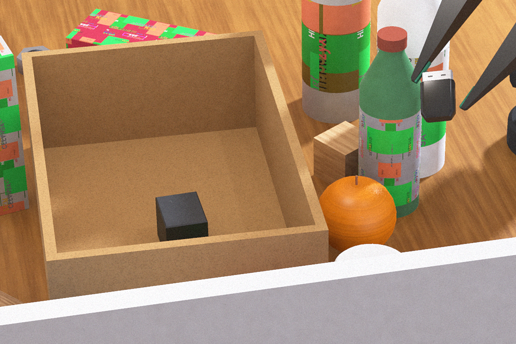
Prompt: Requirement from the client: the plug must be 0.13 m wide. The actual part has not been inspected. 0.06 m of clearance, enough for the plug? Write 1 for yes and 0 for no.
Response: 1

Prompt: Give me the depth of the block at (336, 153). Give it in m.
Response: about 2.03 m

